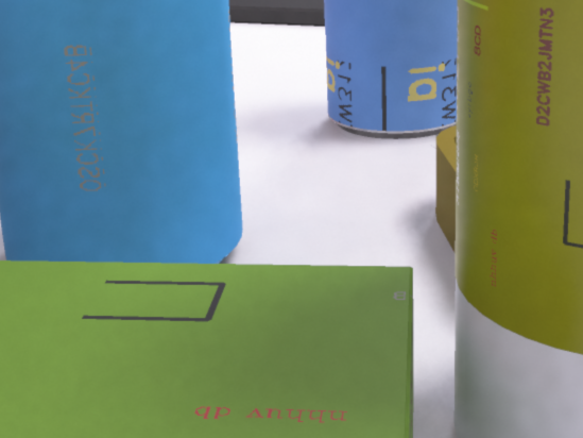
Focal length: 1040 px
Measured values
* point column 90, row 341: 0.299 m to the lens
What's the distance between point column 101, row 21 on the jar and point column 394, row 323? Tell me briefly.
Straight line: 0.161 m.
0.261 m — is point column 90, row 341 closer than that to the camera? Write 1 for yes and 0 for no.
0
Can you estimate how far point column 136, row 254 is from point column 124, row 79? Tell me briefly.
Straight line: 0.072 m.
